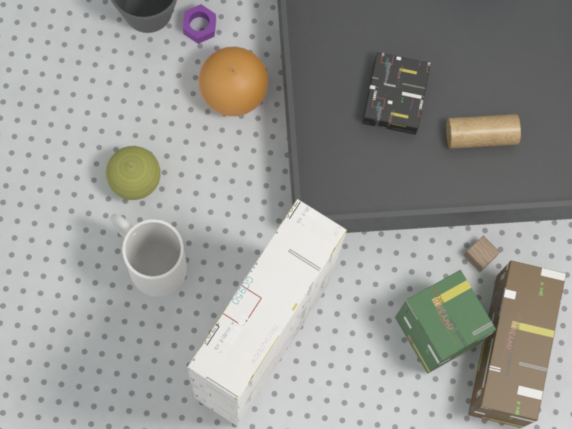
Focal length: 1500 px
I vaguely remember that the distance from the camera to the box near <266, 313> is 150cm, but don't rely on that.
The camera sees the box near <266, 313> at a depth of 146cm.
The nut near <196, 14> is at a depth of 182cm.
